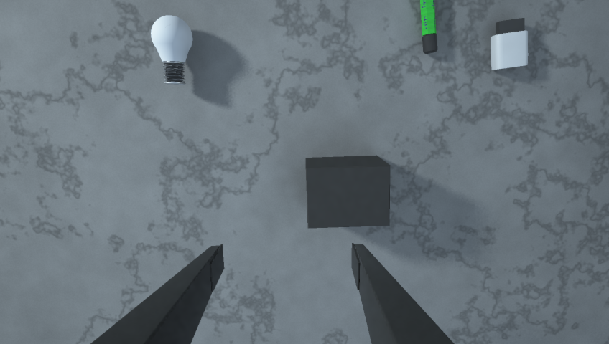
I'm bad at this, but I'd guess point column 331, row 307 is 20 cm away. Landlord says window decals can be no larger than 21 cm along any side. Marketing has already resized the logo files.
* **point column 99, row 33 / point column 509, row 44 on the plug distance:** 27.3 cm
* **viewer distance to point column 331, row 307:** 27.7 cm
